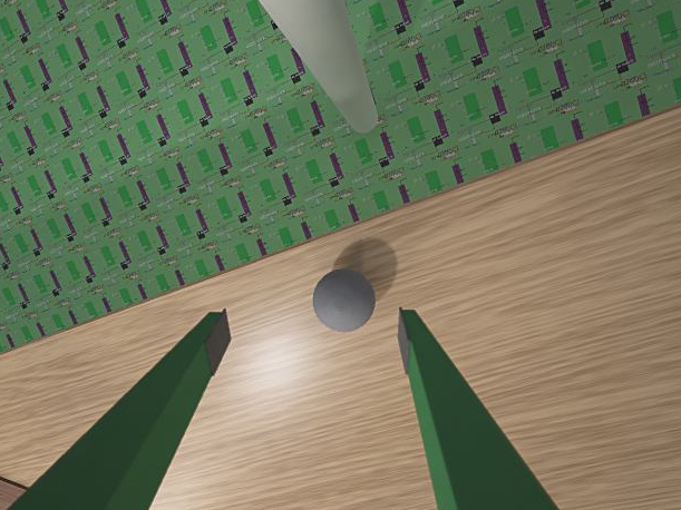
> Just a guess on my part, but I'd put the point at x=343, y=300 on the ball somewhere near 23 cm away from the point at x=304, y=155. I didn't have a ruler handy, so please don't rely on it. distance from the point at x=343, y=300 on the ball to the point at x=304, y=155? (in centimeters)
97.2 cm
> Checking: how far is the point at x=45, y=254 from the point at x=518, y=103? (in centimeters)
174.5 cm
